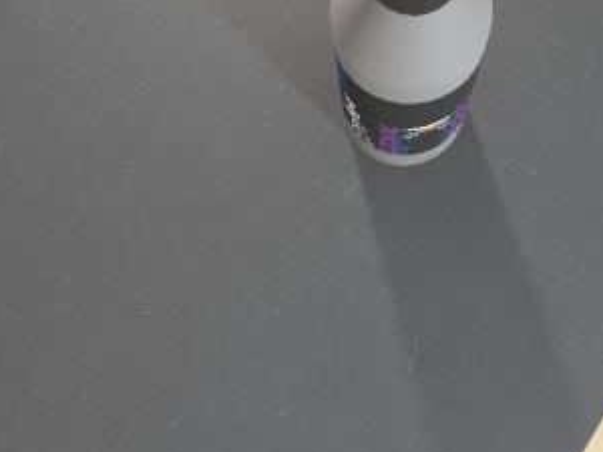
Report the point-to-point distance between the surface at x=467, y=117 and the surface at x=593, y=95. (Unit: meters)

About 0.06m

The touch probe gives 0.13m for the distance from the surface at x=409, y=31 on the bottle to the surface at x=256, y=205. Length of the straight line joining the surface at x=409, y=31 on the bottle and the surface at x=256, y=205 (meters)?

0.13m

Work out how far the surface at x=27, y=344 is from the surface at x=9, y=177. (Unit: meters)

About 0.082m

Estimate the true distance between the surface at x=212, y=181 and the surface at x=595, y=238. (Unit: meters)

About 0.184m

